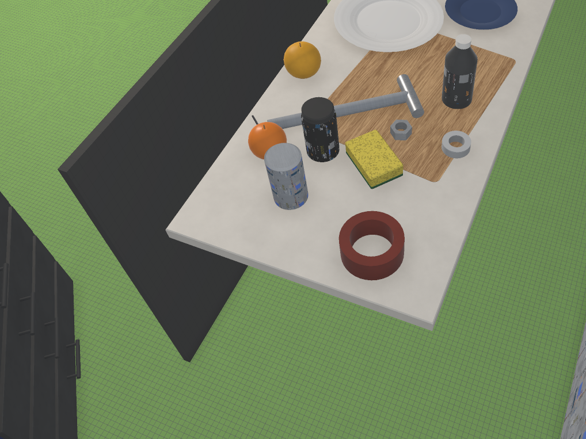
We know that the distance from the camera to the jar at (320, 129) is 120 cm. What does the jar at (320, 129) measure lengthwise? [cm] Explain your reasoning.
Distance = 120.0 cm (from the question)
Endpoints: (316, 97), (324, 161)
Span in the image = sqrt((324 - 316)^2 + (161 - 97)^2) = 64 px
Focal length: about 630 px
True span = distance * span in the image / focal length = 120.0 * 64 / 630 = 12.2 cm
